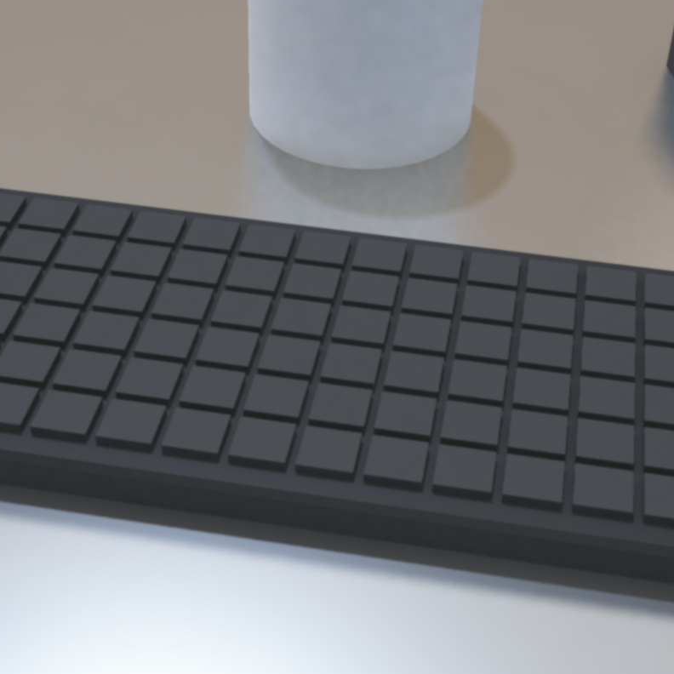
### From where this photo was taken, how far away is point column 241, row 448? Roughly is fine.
The camera is separated from point column 241, row 448 by 0.39 metres.

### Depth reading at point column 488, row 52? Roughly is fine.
Relative to the camera, point column 488, row 52 sits at a depth of 0.61 metres.

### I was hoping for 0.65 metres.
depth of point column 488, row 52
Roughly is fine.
The range from the camera to point column 488, row 52 is 0.61 metres.

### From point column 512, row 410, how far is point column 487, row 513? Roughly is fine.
The segment joining point column 512, row 410 and point column 487, row 513 has a length of 0.04 metres.

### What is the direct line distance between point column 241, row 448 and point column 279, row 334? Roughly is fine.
Straight-line distance, point column 241, row 448 to point column 279, row 334: 0.05 metres.

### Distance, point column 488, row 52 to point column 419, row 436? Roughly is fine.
From point column 488, row 52 to point column 419, row 436 it is 0.27 metres.

